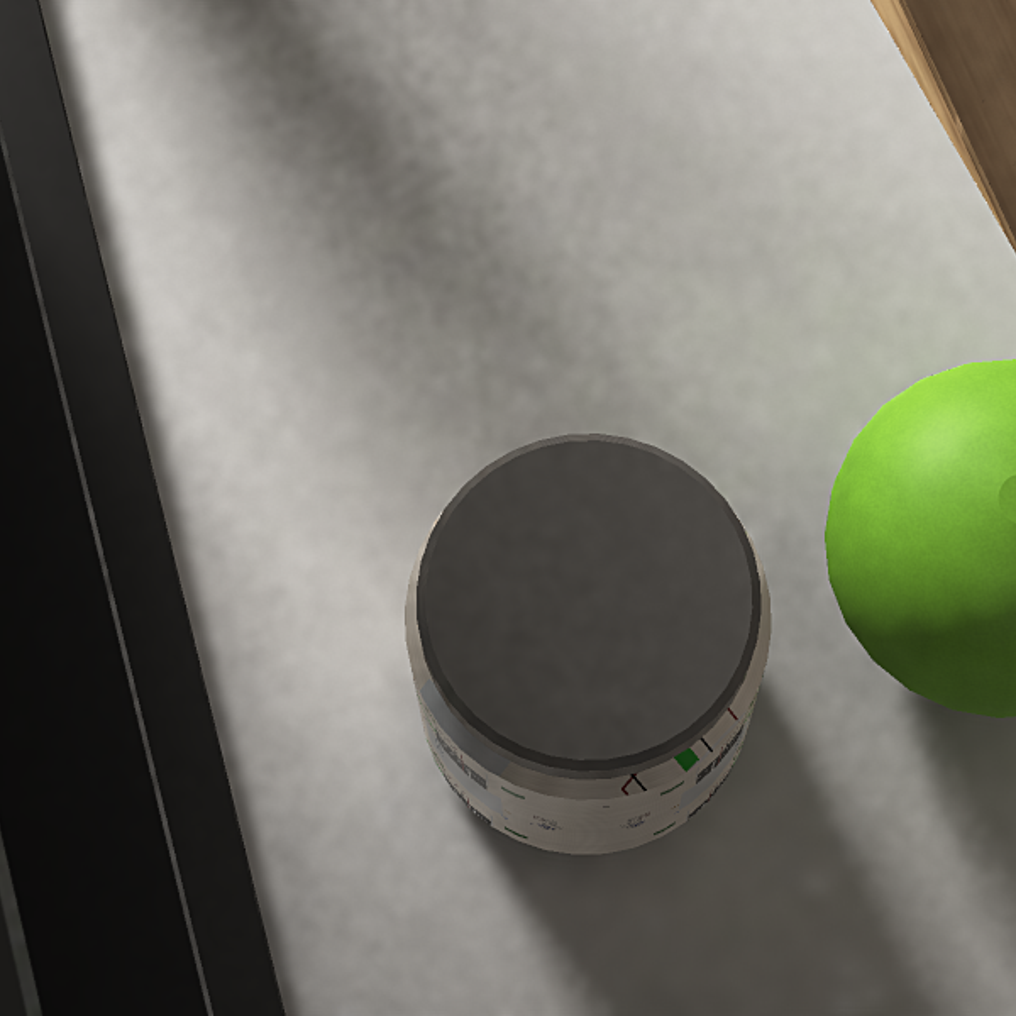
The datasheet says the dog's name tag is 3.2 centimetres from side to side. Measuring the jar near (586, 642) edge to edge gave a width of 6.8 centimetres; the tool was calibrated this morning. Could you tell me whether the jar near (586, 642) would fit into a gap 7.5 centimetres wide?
yes

